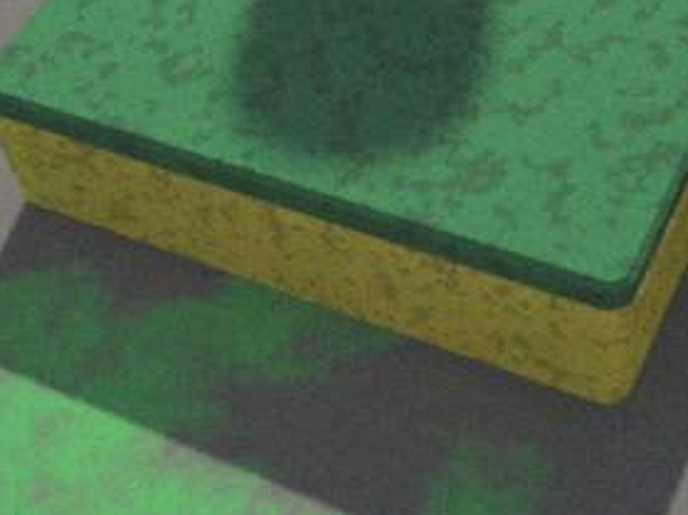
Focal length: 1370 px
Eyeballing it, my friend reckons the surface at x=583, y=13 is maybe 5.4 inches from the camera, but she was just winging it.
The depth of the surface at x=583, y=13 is 7.8 inches.
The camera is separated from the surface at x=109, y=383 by 8 inches.
